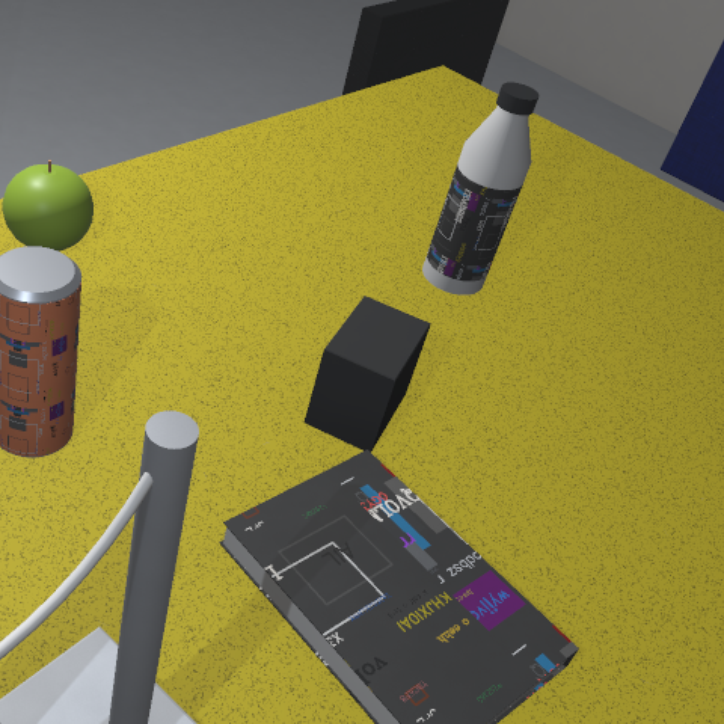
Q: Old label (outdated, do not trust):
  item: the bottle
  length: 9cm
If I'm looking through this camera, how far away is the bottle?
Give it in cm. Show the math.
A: Actual size ≈ 18.1 cm
Endpoints: (450, 291), (520, 85)
Size in pixels = √((520 − 450)² + (291 − 85)²) = 218 px
Focal length ≈ 960 px
Depth = focal length × actual size ÷ size in pixels = 960 × 18.1 ÷ 218 = 79.7 cm
